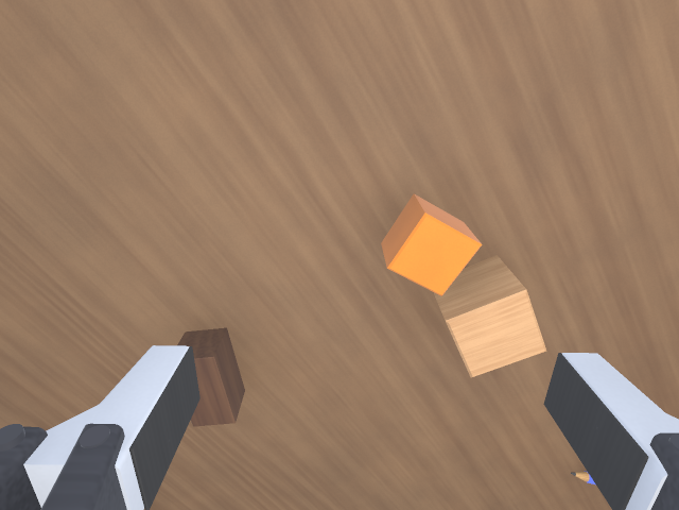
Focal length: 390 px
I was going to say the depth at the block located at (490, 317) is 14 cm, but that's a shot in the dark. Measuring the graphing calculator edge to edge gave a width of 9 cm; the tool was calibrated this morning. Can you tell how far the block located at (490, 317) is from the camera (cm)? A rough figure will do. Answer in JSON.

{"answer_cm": 19}

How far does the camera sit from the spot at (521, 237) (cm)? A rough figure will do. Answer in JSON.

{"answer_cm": 21}

